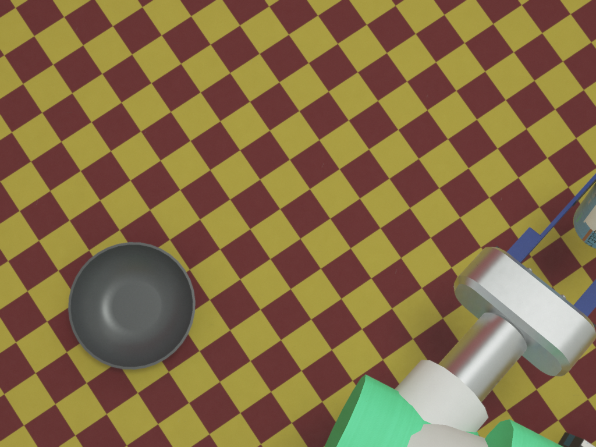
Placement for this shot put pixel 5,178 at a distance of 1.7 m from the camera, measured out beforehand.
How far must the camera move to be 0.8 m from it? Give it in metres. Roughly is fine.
That comes to 0.9 m.
